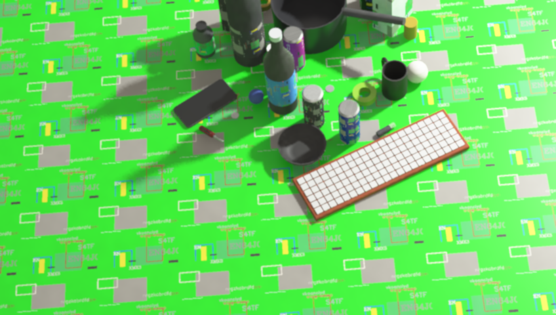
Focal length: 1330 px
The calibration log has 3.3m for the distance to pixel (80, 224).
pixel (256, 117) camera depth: 3.43m.
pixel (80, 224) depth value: 3.3m.
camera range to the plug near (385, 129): 3.37m.
